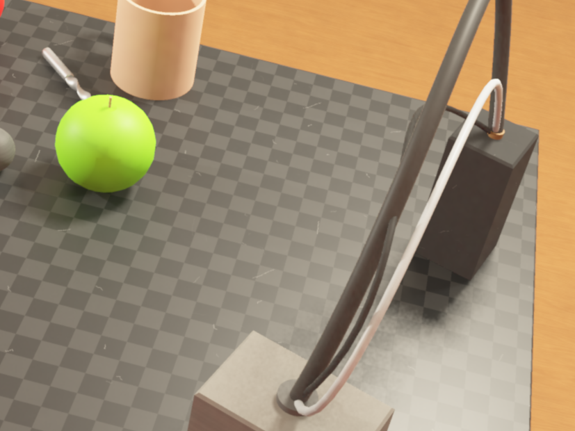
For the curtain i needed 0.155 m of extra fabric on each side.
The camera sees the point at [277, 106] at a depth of 1.178 m.
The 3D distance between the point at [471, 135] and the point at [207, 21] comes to 1.573 m.
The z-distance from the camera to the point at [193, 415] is 0.789 m.
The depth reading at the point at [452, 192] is 0.997 m.
